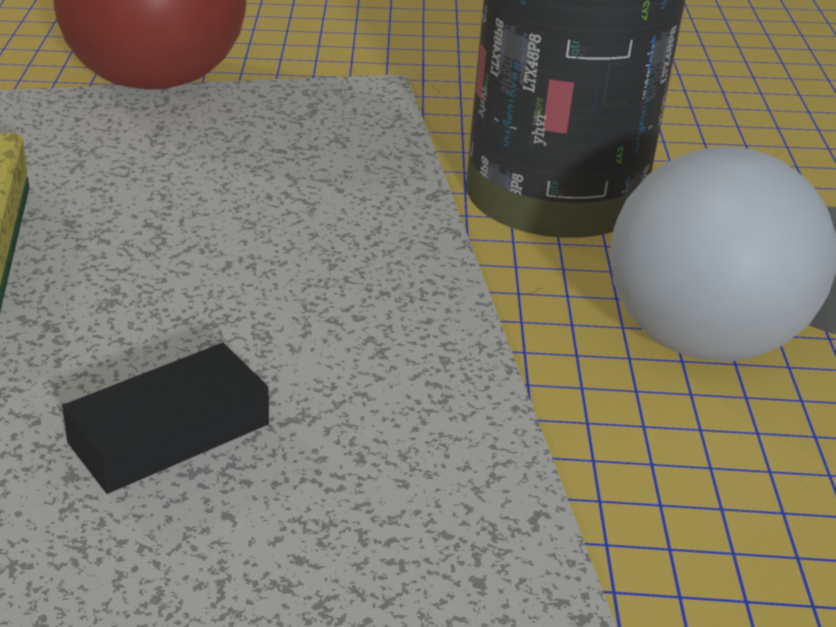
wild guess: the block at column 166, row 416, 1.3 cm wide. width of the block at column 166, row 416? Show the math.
Distance from the camera ~ 36.3 cm
Edge pixels: (149, 370), (187, 459)
Size in the image = sqrt((187 - 149)**2 + (459 - 370)**2) = 97 px
Focal length ~ 1250 px
True size = distance from the camera * size in the image / focal length = 36.3 * 97 / 1250 = 2.8 cm
